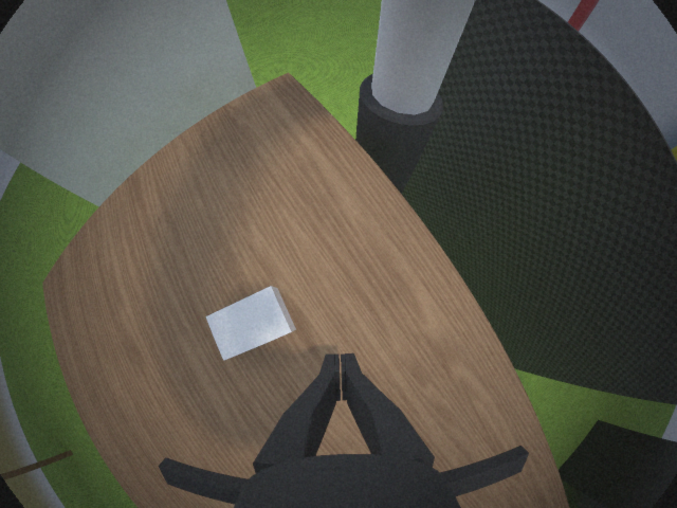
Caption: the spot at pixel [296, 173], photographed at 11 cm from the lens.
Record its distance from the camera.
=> 11 cm.
